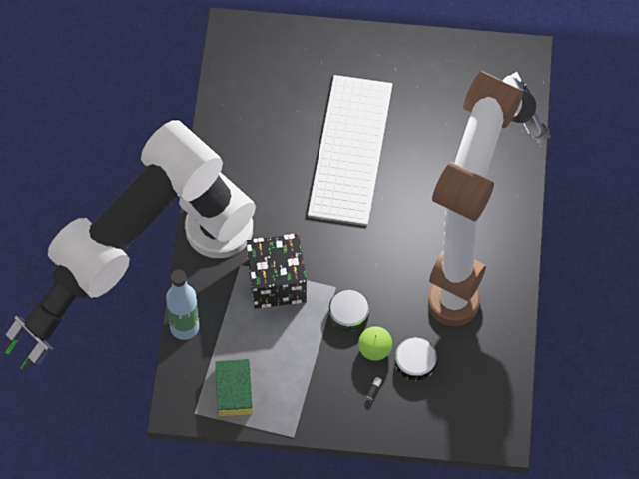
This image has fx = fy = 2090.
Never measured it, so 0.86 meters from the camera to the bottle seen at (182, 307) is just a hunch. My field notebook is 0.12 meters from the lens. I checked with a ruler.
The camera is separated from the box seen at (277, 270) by 4.32 meters.
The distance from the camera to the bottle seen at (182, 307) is 4.22 meters.
